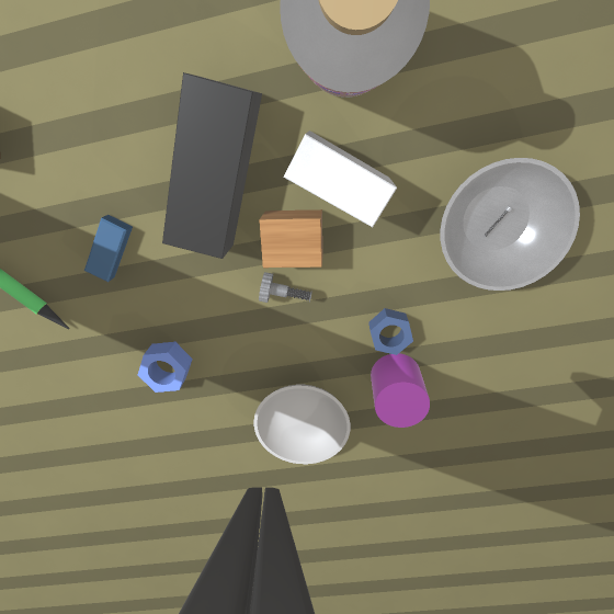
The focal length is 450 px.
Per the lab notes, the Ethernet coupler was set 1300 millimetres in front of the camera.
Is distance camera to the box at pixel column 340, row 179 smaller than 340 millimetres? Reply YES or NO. YES
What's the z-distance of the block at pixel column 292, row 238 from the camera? 330 millimetres
